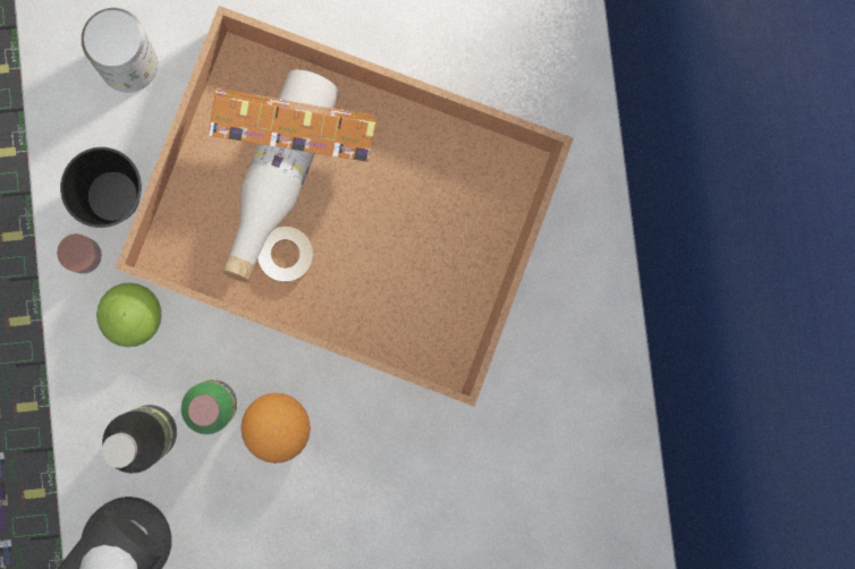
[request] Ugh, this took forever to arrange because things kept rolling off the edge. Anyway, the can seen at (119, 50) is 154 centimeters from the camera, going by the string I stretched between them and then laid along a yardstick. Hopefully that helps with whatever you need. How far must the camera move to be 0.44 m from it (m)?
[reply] 1.1
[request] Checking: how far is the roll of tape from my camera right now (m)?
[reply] 1.64
